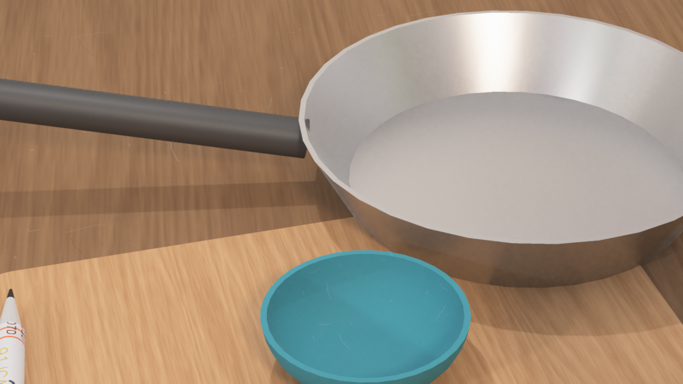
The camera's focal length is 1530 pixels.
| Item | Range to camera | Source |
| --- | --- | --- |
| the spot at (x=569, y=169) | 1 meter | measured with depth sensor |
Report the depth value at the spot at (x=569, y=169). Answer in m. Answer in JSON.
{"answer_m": 1}
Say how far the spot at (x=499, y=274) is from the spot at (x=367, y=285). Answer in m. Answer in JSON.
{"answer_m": 0.08}
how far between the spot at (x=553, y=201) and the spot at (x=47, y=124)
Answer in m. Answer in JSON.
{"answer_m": 0.32}
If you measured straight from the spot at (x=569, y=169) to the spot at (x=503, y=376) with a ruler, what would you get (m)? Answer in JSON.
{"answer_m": 0.21}
